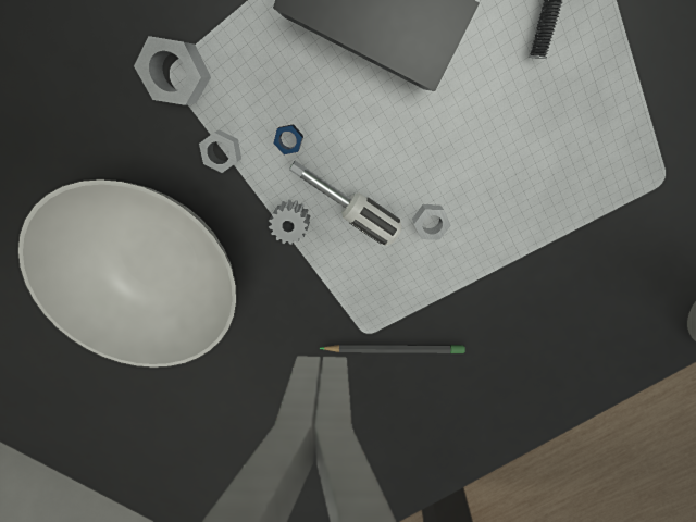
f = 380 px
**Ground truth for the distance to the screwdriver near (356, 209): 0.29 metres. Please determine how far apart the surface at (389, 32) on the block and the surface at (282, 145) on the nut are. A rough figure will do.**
I get 0.11 metres.

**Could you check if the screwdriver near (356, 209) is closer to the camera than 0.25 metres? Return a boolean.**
False

